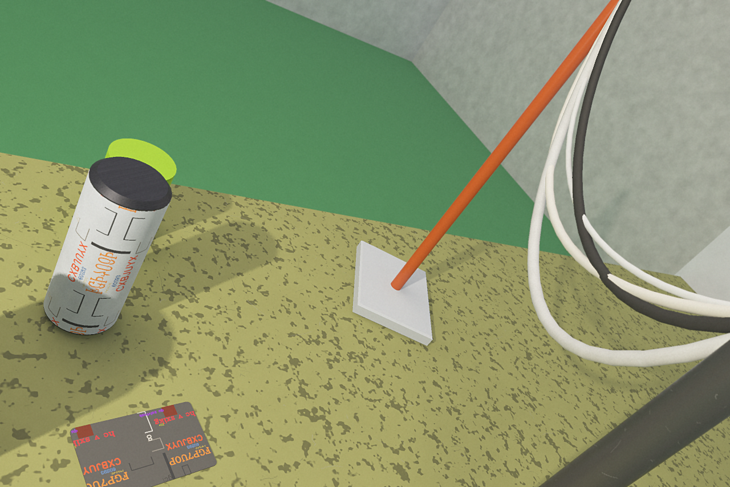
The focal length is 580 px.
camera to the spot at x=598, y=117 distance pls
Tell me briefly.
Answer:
Approximately 309.6 centimetres.
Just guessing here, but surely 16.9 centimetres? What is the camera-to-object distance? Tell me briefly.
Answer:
Somewhere near 309.6 centimetres.
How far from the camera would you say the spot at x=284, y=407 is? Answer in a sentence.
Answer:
The spot at x=284, y=407 sits about 48.2 centimetres away.
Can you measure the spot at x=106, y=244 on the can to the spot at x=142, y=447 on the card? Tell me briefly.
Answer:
Somewhere around 14 centimetres.
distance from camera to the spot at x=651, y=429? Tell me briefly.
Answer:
About 26.7 centimetres.
